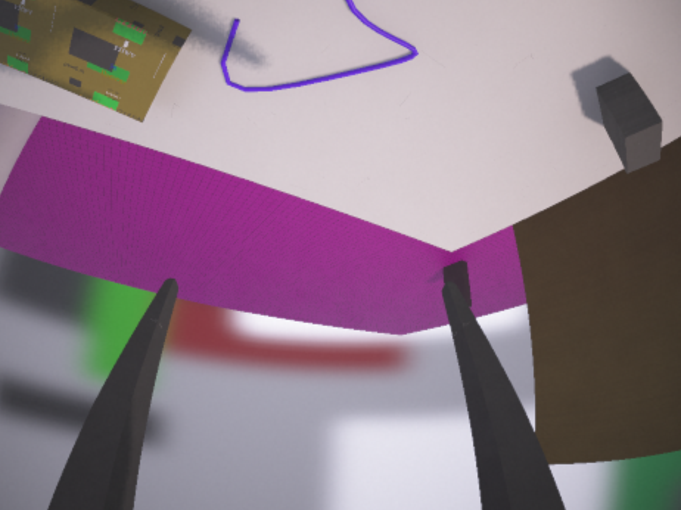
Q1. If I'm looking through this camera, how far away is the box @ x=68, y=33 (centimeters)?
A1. Estimated at 10.4cm.

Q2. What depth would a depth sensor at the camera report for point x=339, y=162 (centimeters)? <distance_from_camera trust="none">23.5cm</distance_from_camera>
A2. Approximately 25.2cm.

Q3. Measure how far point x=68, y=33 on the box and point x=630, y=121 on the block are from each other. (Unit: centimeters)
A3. roughly 32cm

